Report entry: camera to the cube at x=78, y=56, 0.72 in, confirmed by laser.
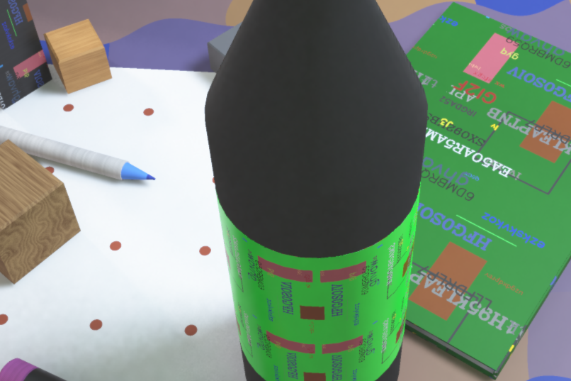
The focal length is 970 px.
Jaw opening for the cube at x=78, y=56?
Something like 1.2 in.
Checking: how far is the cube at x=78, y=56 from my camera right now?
It looks closer to 22.3 in, so I'd double-check that 0.72 in.
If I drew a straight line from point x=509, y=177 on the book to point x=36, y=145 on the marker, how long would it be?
It's about 10.4 in.
